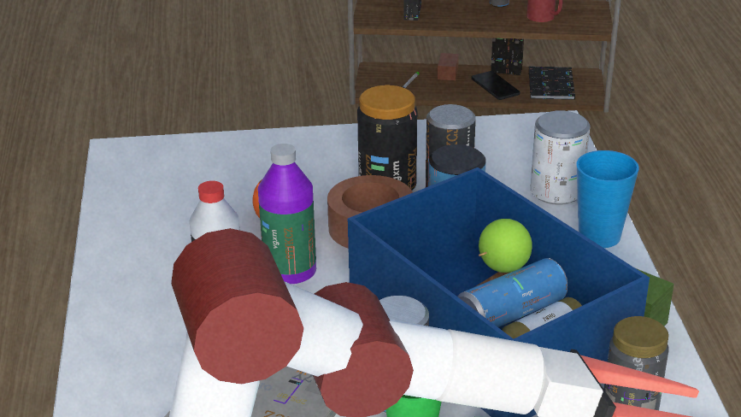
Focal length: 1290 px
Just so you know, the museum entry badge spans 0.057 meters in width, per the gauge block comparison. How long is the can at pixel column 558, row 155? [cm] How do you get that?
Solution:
Distance ≈ 175.6 cm
Endpoints: (556, 204), (563, 111)
Apparent span = sqrt((563 - 556)^2 + (204 - 111)^2) = 93 px
Physical span = distance * apparent span / focal length = 175.6 * 93 / 1290 = 12.7 cm
